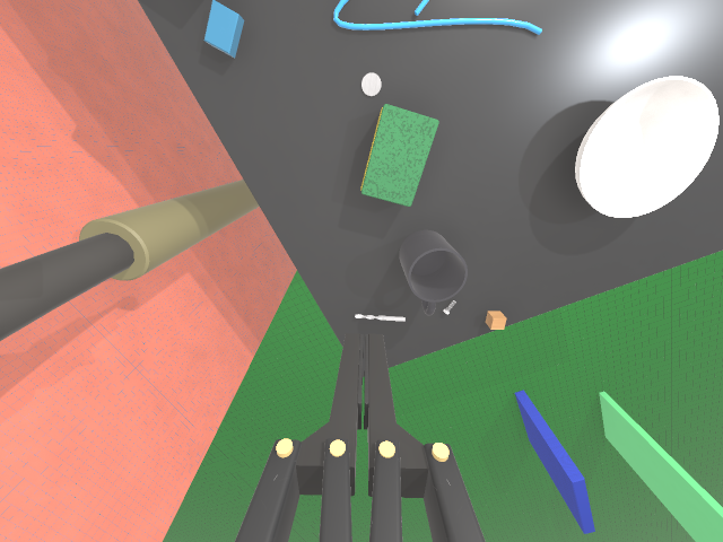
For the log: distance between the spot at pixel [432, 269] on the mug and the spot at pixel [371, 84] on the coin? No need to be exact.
25cm.

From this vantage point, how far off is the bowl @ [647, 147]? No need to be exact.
35cm.

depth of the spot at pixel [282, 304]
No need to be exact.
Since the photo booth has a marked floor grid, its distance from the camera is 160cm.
160cm.

